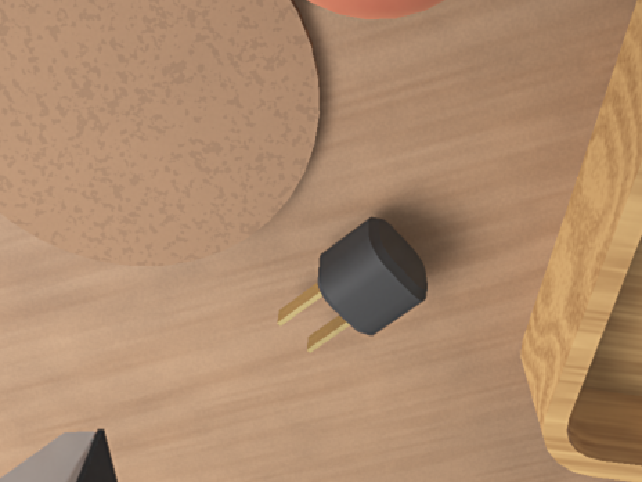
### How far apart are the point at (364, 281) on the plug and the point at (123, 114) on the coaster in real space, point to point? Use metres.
Approximately 0.077 m

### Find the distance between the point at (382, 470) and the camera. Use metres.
Approximately 0.281 m

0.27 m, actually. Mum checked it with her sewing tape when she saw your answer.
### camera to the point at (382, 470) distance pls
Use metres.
0.27 m

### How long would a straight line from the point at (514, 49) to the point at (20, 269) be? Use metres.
Approximately 0.149 m

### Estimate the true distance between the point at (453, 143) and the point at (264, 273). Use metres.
Approximately 0.065 m

